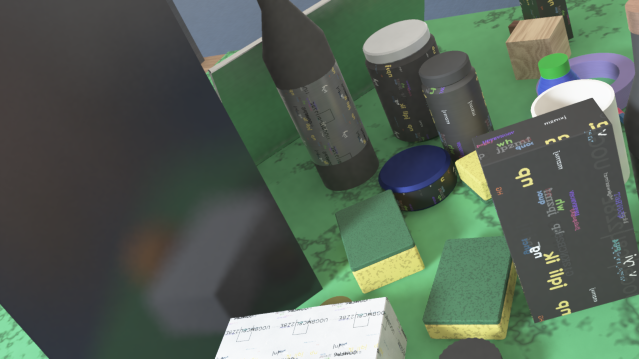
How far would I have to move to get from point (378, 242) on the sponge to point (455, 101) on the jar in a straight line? 18.1 cm
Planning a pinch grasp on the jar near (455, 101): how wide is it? 5.9 cm
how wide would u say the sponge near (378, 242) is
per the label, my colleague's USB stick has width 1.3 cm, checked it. 6.7 cm
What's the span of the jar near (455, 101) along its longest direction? 11.6 cm
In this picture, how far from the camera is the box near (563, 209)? 52.6 cm
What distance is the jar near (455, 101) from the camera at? 76 cm
